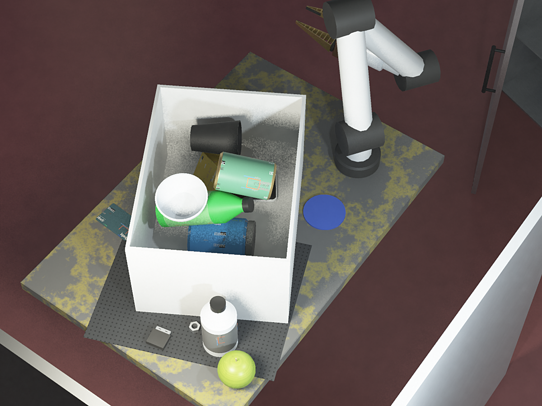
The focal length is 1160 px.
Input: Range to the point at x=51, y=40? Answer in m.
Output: 3.69 metres.
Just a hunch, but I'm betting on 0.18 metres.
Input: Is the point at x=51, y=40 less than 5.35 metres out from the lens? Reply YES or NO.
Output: YES.
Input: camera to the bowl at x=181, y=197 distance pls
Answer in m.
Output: 2.23 metres.
